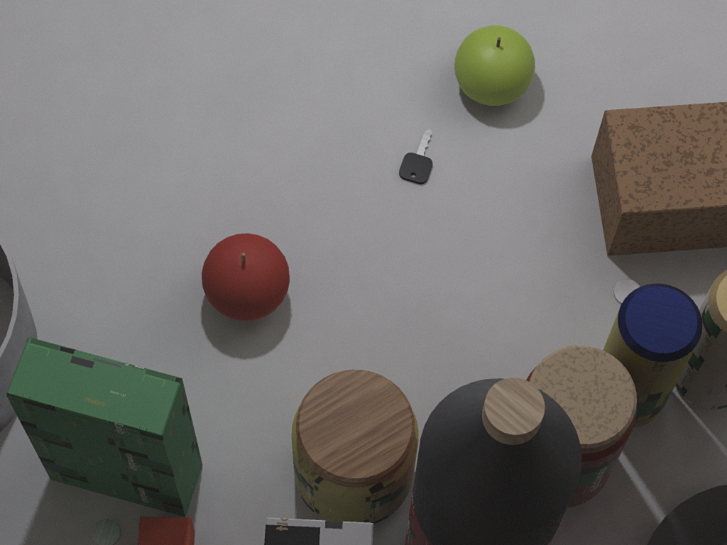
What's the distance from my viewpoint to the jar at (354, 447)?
104.6 cm
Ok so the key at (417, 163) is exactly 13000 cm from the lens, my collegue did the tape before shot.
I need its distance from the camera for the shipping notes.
Roughly 123.7 cm. The 13000 cm figure must have the wrong number or unit.
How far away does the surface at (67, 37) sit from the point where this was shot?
127.9 cm
